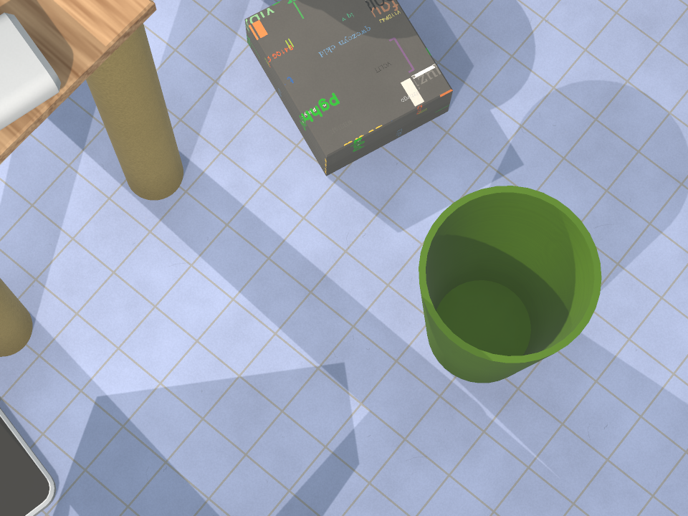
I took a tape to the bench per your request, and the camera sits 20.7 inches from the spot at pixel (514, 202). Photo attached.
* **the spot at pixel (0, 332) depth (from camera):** 22 inches
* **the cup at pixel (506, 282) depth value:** 23.5 inches
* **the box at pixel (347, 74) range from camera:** 23.6 inches
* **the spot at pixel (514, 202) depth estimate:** 20.7 inches
